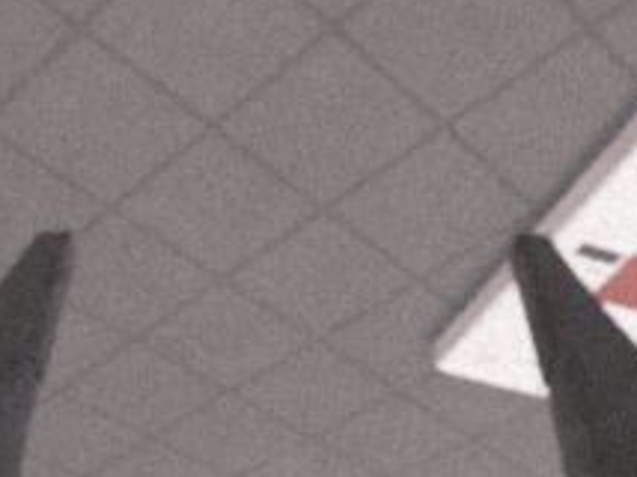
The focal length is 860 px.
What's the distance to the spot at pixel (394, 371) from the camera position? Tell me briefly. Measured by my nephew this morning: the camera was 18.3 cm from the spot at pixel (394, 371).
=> That's 18.3 cm.
